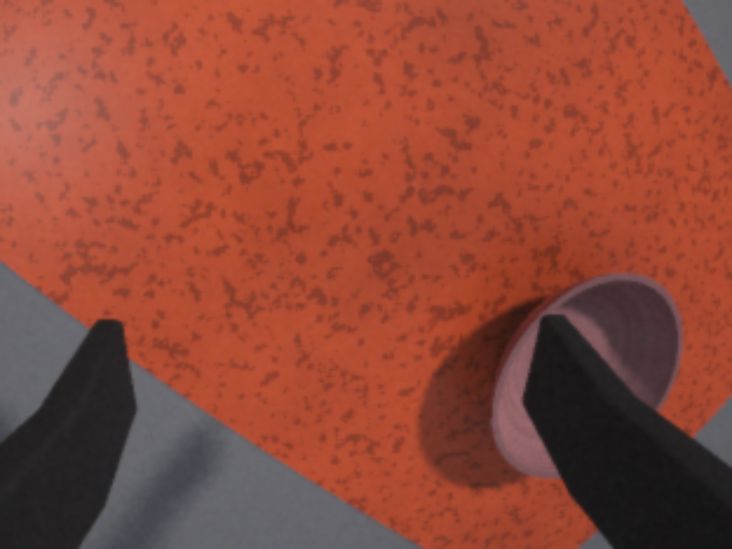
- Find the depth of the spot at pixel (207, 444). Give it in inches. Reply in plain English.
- 9 inches from the camera.
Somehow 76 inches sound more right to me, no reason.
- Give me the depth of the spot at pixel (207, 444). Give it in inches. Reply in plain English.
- Close to 9 inches.
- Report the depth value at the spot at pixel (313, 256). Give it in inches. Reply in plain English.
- Around 9 inches.
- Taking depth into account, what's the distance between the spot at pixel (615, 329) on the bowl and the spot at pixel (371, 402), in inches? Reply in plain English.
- Roughly 5 inches in a straight line.
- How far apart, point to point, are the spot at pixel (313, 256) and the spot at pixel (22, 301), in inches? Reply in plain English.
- I get 5 inches.
